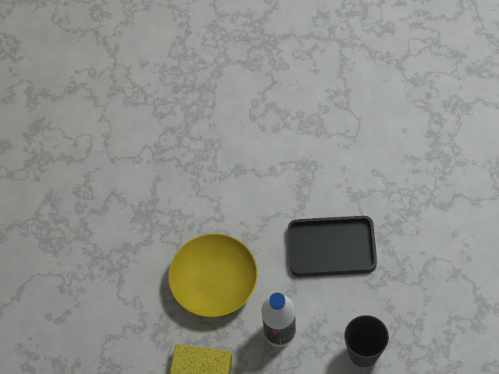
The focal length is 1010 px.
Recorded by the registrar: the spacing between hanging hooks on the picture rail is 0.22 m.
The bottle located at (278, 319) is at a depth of 1.92 m.
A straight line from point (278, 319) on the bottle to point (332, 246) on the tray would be 0.28 m long.
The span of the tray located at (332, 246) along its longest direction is 0.18 m.
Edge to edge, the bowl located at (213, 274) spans 0.18 m.
